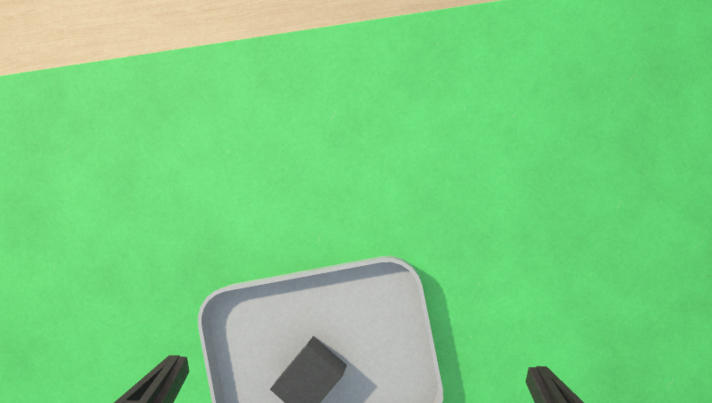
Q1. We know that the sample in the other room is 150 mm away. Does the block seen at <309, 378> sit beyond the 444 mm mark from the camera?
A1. Nope.

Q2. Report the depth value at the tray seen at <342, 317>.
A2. 374 mm.

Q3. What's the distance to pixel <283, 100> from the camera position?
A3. 386 mm.

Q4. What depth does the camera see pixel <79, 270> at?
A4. 404 mm.

